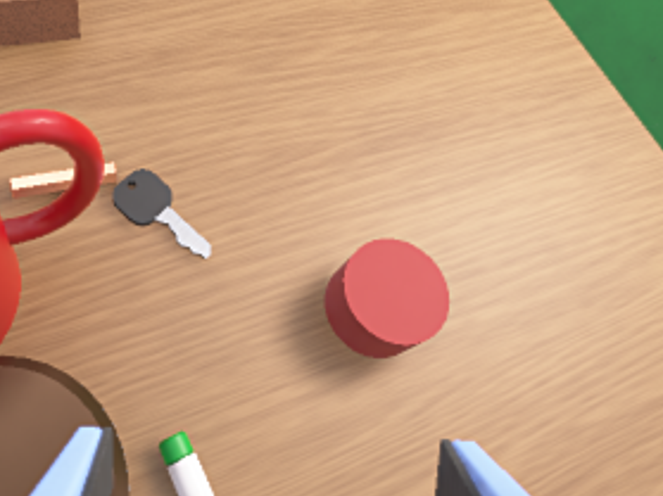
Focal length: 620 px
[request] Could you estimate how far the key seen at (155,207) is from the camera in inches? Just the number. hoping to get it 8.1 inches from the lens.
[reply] 9.9
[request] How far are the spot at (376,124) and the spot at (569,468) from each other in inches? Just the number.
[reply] 6.4
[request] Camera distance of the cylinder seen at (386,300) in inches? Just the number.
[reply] 9.7
